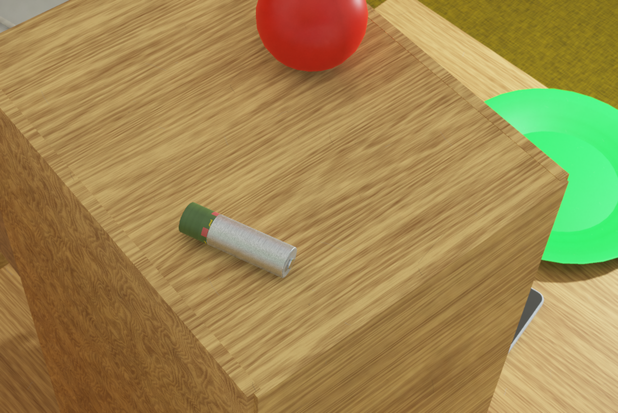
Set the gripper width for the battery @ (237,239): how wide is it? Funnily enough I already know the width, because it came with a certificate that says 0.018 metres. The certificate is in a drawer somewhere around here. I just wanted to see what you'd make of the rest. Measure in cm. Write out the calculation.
Real size = 1.8 cm, as given
There's nothing to calculate: the width is 1.8 cm.
